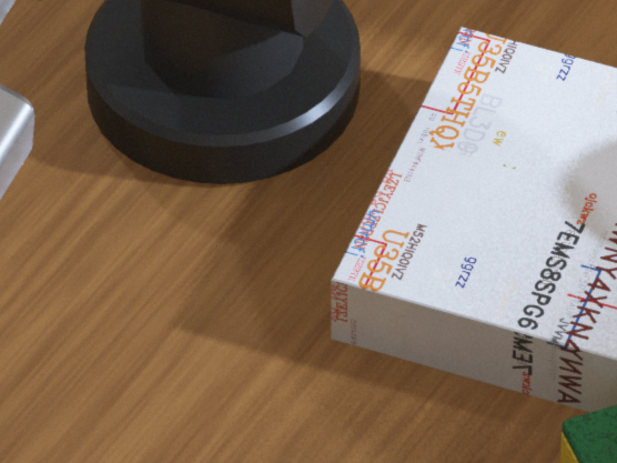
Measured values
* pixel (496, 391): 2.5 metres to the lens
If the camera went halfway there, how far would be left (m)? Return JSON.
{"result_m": 1.25}
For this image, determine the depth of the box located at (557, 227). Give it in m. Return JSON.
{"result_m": 2.51}
